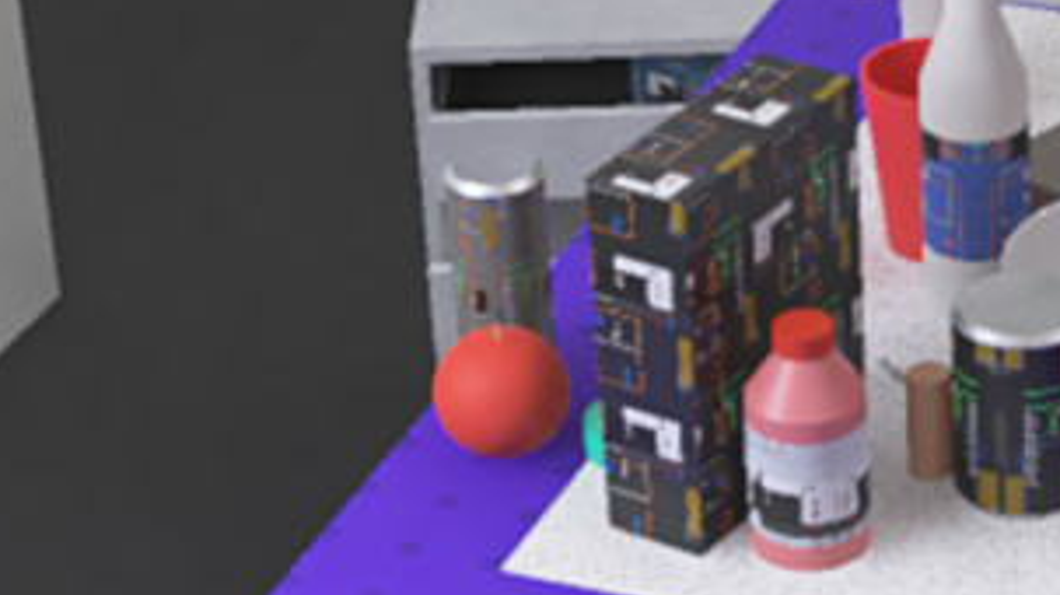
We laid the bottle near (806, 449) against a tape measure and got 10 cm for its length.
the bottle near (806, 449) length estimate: 10 cm
